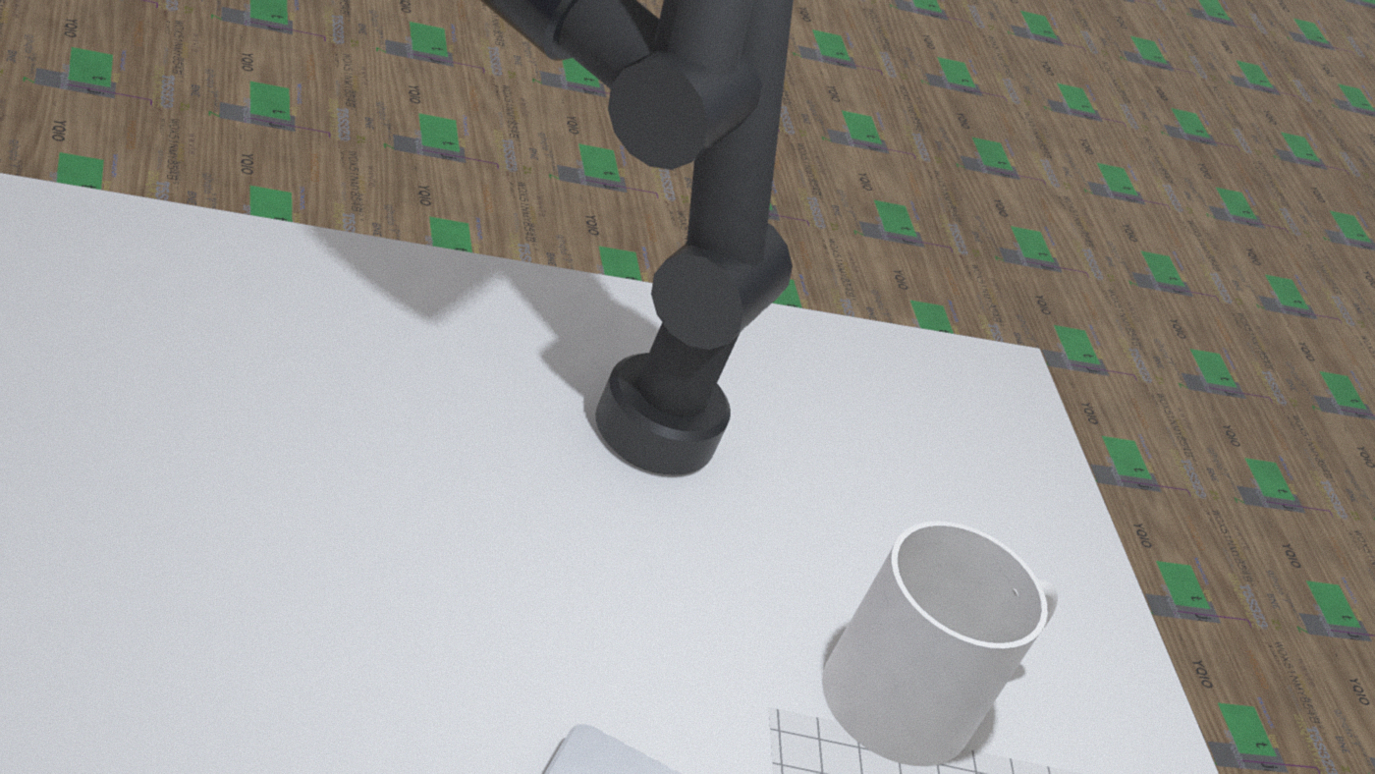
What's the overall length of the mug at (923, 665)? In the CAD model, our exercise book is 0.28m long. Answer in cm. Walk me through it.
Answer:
Distance ~ 107.2 cm
Edge pixels: (862, 745), (999, 541)
Size in pixels = sqrt((999 - 862)**2 + (745 - 541)**2) = 246 px
Focal length ~ 2040 px
Physical size = distance * size in pixels / focal length = 107.2 * 246 / 2040 = 12.9 cm
